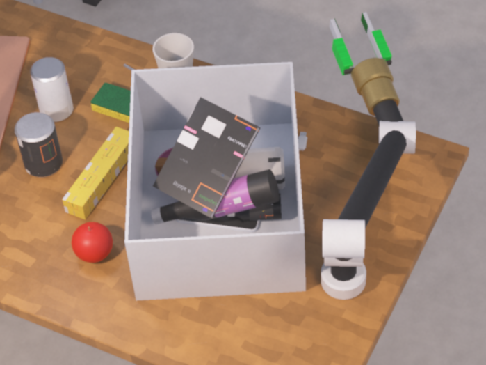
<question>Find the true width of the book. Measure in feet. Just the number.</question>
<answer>0.4</answer>
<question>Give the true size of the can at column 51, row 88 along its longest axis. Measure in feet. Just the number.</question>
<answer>0.4</answer>
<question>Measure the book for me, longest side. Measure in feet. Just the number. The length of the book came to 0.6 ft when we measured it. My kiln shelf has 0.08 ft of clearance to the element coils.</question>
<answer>0.6</answer>
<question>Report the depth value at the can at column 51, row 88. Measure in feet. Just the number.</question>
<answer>8.4</answer>
